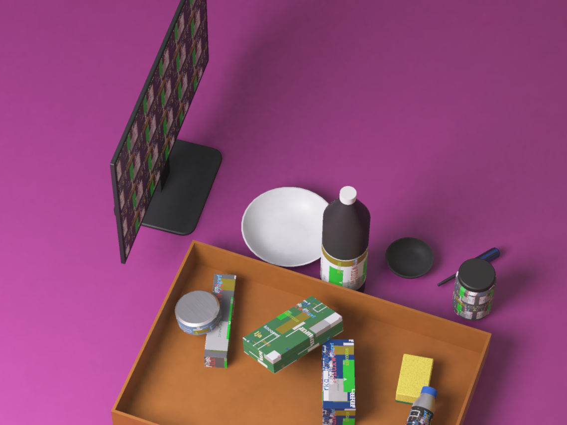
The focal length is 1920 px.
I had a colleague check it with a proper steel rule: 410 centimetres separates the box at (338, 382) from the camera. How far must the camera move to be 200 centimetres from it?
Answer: 210 centimetres
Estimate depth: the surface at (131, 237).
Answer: 423 centimetres
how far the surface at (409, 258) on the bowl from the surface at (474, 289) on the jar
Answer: 24 centimetres
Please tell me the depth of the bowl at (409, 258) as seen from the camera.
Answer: 437 centimetres
